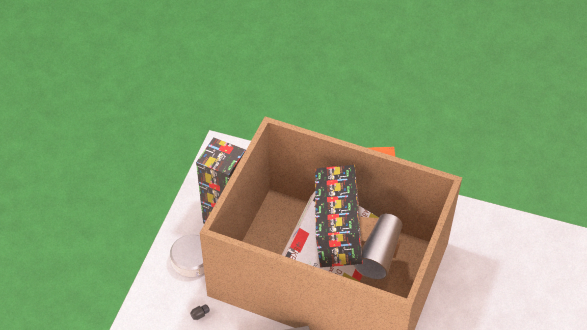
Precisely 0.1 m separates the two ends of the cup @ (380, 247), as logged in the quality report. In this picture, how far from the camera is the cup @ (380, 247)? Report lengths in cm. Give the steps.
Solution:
Actual span ≈ 10.0 cm (as stated)
Edge pixels: (367, 277), (395, 216)
Span in pixels = √((395 − 367)² + (277 − 216)²) = 67 px
Focal length ≈ 1030 px
Distance from the camera = focal length × actual span ÷ span in pixels = 1030 × 10.0 ÷ 67 = 153.7 cm
